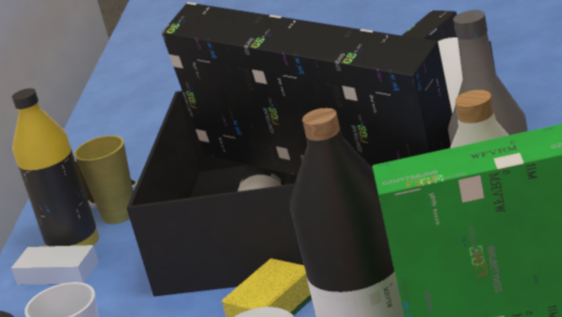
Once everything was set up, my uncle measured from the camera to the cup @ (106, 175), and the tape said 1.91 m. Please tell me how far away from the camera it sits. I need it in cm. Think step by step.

Depth = 191.0 cm, as given
Answer: 191.0 cm
